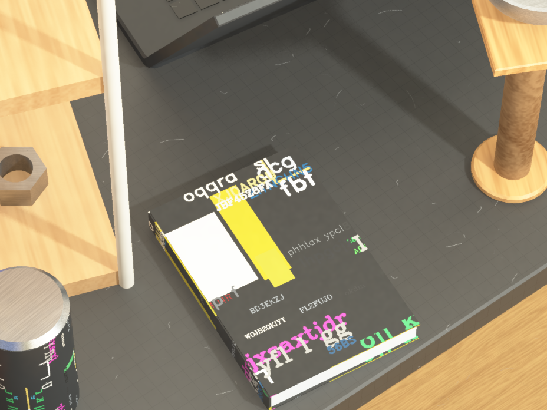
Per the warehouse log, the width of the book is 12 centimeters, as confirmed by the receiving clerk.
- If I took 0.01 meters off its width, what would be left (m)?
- 0.11 meters.
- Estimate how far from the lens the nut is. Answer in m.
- 1.77 meters.
